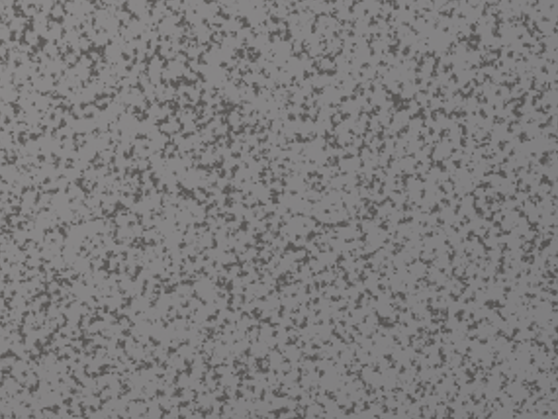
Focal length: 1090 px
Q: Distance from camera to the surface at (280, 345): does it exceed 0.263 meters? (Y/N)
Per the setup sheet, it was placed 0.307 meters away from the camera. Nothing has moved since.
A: Y
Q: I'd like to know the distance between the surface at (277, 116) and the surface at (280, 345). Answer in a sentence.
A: I get 0.064 meters.
